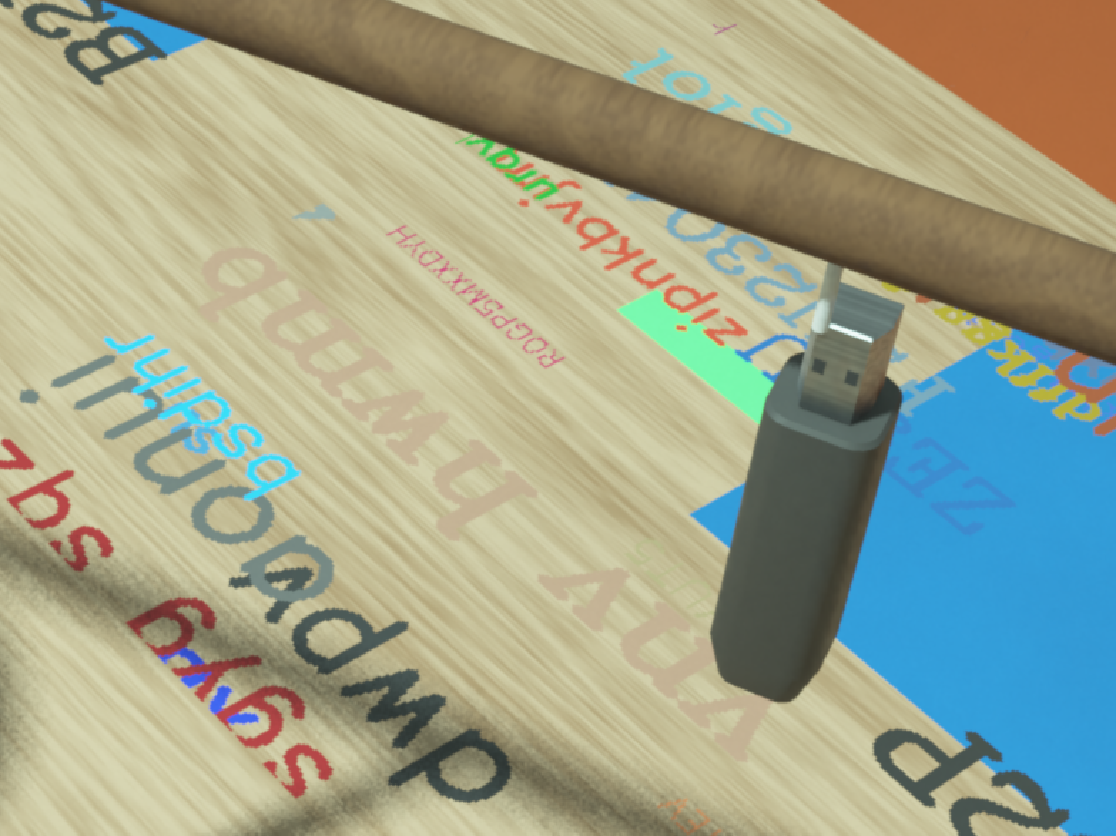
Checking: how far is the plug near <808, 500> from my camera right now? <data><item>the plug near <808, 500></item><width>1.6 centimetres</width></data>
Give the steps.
Actual span ≈ 1.6 cm (given)
Endpoints: (747, 475), (872, 509)
Apparent span = √((872 - 747)² + (509 - 475)²) = 130 px
Focal length ≈ 3000 px
Distance from the camera = focal length × actual span / apparent span = 3000 × 1.6 / 130 = 36.9 cm
